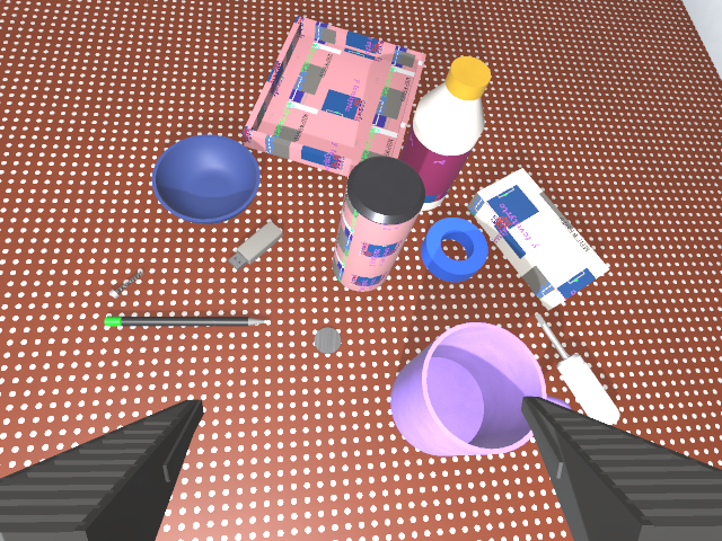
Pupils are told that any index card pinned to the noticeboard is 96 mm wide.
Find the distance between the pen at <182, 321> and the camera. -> 366 mm
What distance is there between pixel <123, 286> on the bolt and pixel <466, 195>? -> 332 mm
